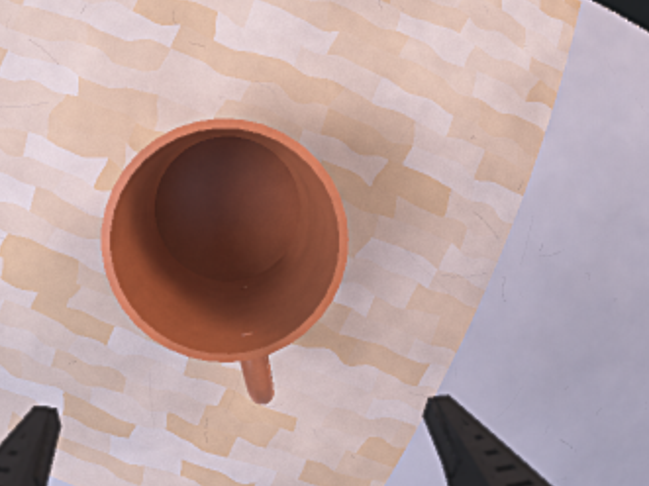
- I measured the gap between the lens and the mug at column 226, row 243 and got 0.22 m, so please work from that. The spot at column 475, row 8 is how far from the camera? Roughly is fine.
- Approx. 0.22 m
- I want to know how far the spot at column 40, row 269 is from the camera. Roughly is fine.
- Approx. 0.21 m
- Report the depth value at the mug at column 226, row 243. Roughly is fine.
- 0.22 m
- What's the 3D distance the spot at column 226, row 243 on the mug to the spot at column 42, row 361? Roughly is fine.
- Approx. 0.1 m
